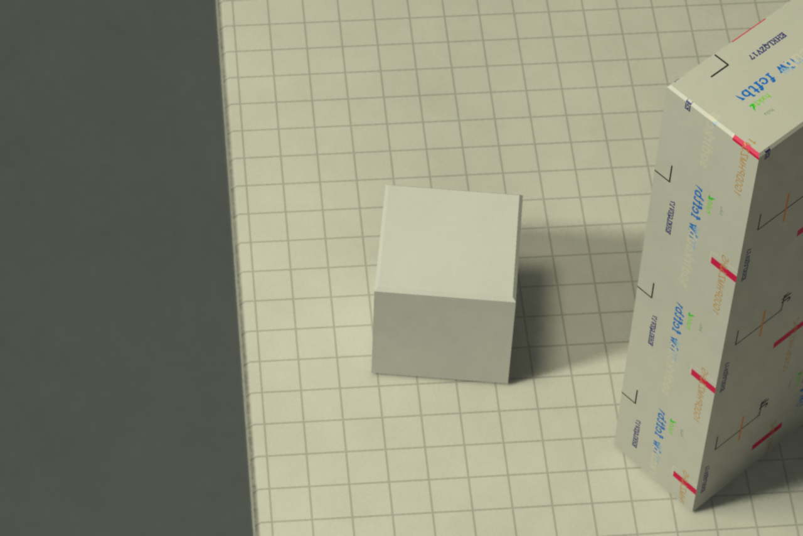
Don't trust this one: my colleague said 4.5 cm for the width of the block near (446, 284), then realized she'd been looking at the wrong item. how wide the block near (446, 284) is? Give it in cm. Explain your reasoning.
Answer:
Distance ≈ 94.6 cm
Edge pixels: (376, 278), (516, 289)
Apparent span = √((516 − 376)² + (289 − 278)²) = 140 px
Focal length ≈ 2930 px
True span = distance × apparent span ÷ focal length = 94.6 × 140 ÷ 2930 = 4.5 cm
